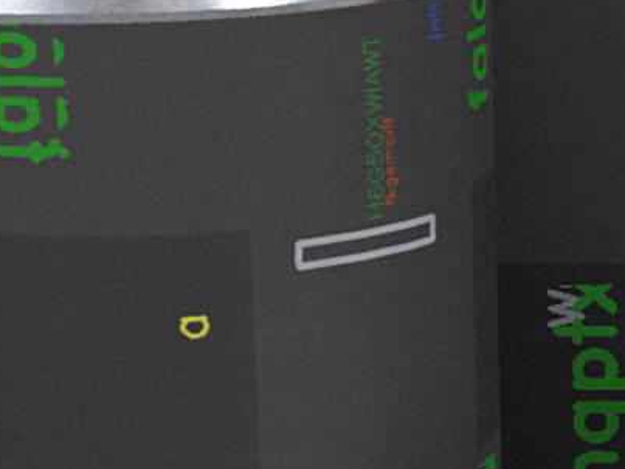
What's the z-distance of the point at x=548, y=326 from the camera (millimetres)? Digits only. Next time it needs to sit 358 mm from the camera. 405
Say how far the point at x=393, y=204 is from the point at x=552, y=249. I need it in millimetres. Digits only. 80
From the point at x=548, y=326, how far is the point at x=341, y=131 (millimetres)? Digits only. 92
